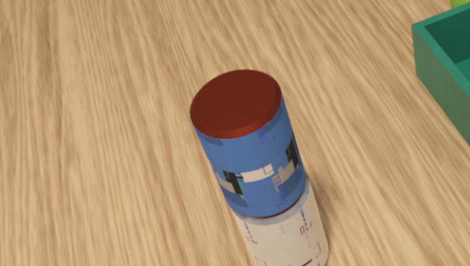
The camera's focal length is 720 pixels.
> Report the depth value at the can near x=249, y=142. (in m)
Roughly 0.539 meters from the viewpoint.
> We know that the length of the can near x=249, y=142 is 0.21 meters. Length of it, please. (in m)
It's 0.21 meters long.
